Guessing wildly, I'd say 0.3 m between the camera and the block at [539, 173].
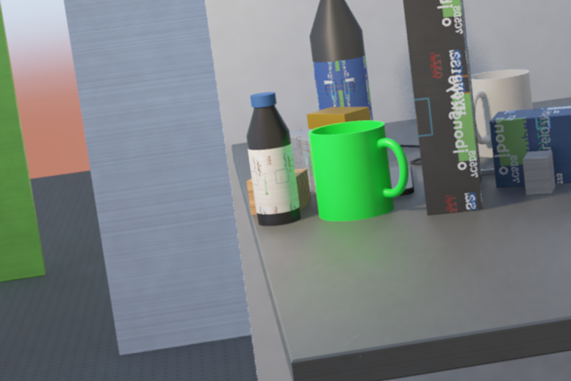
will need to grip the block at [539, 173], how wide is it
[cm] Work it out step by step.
Distance ≈ 158.3 cm
Edge pixels: (524, 174), (553, 171)
Size in the image = √((553 − 524)² + (174 − 171)²) = 29 px
Focal length ≈ 1350 px
Actual size = distance × size in the image / focal length = 158.3 × 29 / 1350 = 3.4 cm
